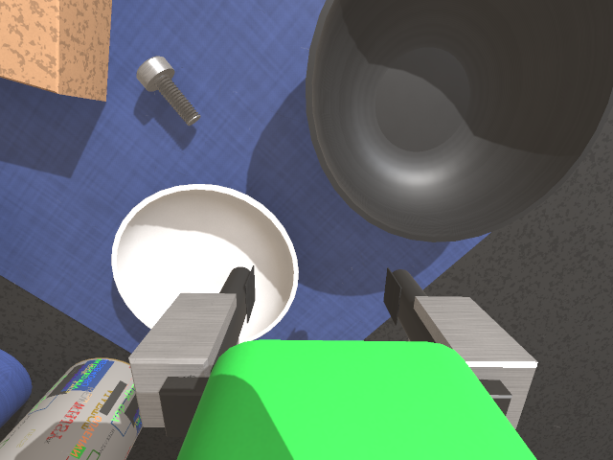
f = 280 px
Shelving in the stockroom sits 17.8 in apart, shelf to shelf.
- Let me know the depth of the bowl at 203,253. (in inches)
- ~7.9 in
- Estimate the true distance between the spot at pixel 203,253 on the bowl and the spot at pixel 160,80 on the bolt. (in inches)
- ~4.3 in
